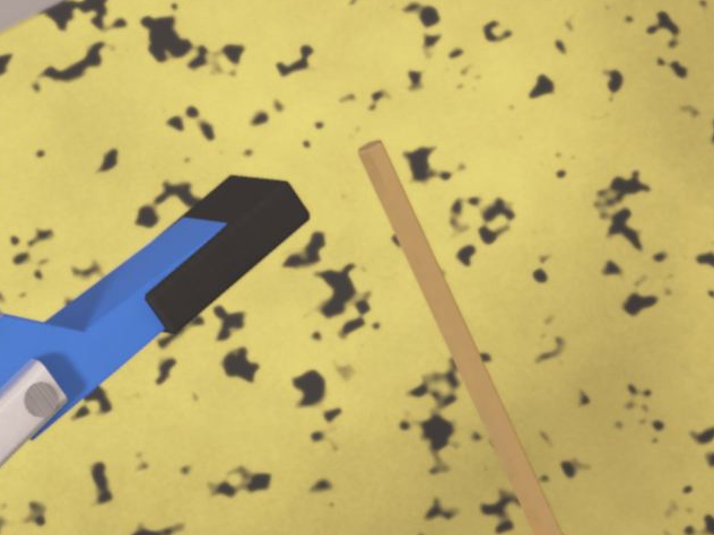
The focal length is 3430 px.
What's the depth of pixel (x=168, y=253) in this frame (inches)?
17.9 inches
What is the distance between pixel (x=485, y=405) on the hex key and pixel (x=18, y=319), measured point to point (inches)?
2.9 inches
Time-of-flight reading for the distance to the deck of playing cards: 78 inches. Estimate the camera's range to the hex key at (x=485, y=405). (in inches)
18.9 inches
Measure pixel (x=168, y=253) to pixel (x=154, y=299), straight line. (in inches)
0.4 inches
